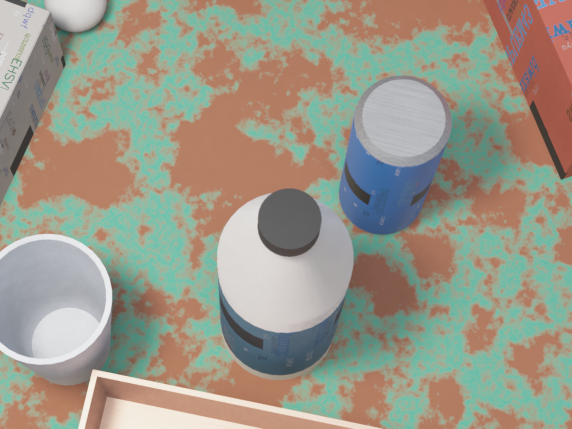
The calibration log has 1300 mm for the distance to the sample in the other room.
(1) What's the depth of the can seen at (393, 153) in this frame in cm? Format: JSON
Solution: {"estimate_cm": 76.4}
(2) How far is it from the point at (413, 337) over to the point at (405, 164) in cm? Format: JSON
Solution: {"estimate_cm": 14.7}
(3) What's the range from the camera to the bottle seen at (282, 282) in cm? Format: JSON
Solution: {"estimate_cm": 69.8}
